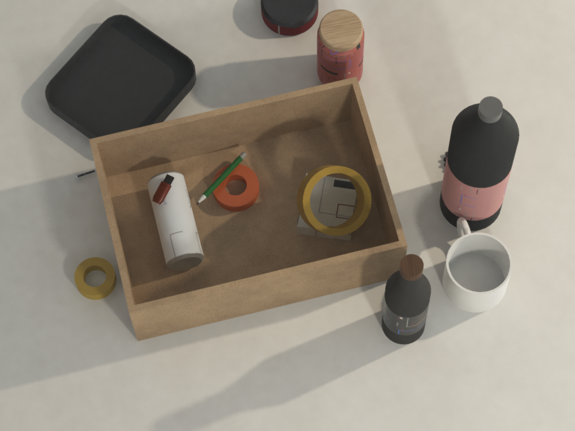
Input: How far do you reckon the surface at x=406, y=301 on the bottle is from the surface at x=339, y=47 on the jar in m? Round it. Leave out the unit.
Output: 0.4
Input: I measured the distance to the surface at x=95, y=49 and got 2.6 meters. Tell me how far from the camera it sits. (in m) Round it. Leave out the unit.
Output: 2.6
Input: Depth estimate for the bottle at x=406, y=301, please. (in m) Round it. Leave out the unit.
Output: 2.3
